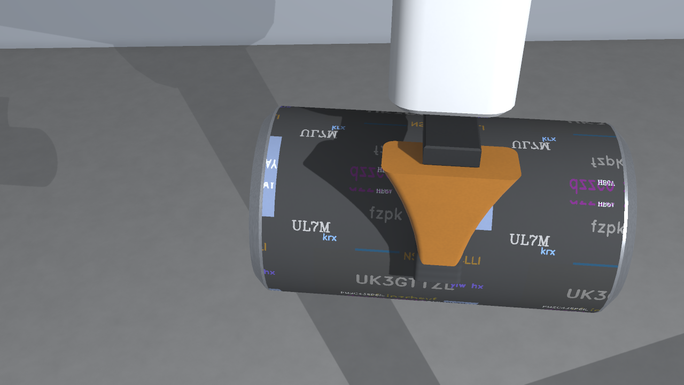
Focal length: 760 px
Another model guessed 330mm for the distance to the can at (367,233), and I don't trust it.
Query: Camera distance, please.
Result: About 238mm from the camera.
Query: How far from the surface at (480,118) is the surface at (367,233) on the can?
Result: Roughly 57mm.
